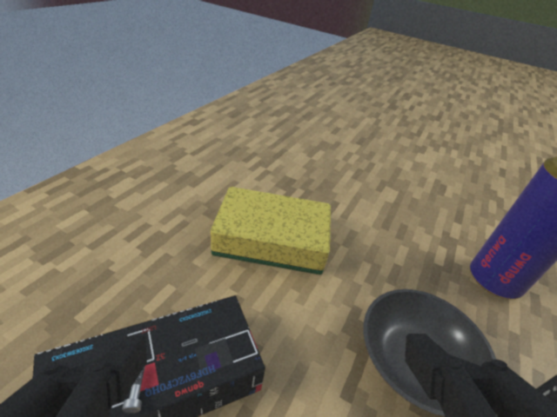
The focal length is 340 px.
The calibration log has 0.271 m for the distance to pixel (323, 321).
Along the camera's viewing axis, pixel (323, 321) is 0.271 m out.
